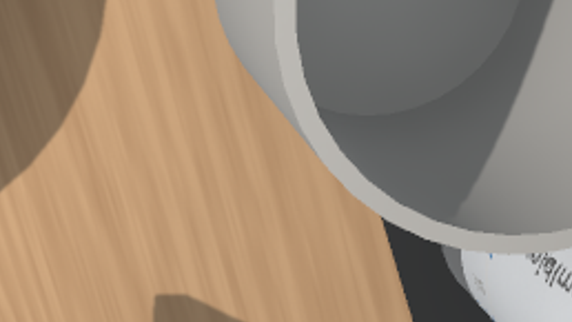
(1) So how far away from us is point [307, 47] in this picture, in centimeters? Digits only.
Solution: 21.9
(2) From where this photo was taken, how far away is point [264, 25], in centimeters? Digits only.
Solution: 14
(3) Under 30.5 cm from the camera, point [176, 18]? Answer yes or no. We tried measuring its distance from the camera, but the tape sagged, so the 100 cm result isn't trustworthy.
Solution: Yes
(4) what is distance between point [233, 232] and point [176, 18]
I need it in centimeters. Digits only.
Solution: 5.4
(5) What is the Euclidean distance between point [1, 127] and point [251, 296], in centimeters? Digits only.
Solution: 7.5
